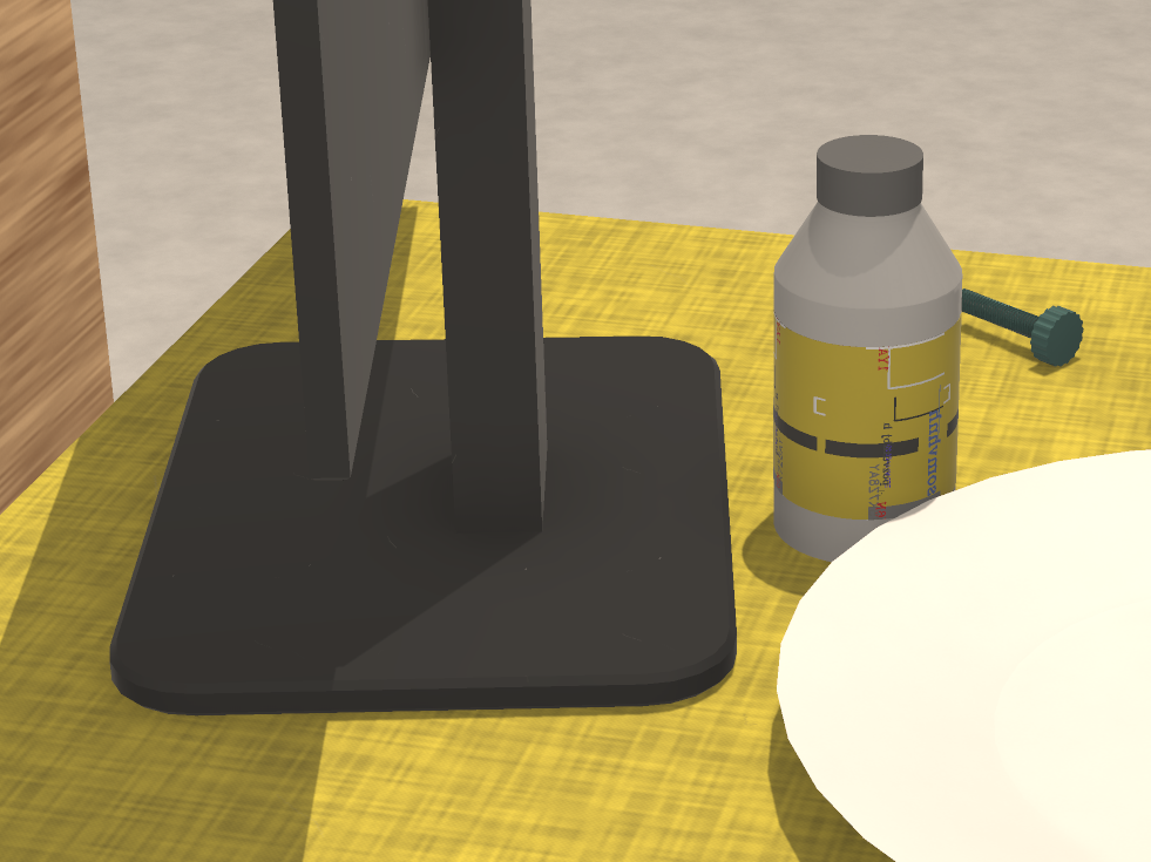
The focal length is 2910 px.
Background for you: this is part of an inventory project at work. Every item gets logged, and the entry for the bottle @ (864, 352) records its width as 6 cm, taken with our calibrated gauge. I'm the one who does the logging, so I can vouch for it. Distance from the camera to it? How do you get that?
True span = 6.0 cm (given)
Edges: (773, 348), (960, 348)
Span in pixels = 960 - 773 = 187 px
Depth = focal length · true span / span in pixels = 2910 · 6.0 / 187 = 93.4 cm
